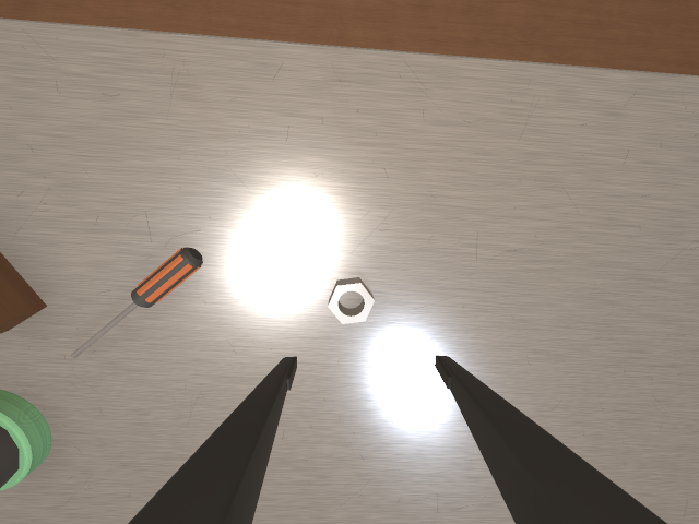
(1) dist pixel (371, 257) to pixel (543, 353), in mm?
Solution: 179 mm
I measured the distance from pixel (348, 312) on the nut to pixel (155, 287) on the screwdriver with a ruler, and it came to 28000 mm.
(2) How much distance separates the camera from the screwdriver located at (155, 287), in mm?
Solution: 214 mm
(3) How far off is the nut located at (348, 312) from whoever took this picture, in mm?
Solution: 232 mm
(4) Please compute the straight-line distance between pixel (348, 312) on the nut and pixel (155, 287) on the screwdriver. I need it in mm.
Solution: It looks closer to 148 mm, so I'd double-check that 28000 mm.
